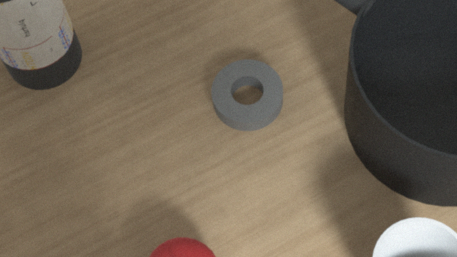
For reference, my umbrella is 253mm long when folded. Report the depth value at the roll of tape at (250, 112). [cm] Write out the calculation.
True size ≈ 6.9 cm
Edges: (211, 95), (282, 95)
Apparent size = 282 − 211 = 71 px
Focal length ≈ 810 px
Depth = focal length × true size ÷ apparent size = 810 × 6.9 ÷ 71 = 78.7 cm
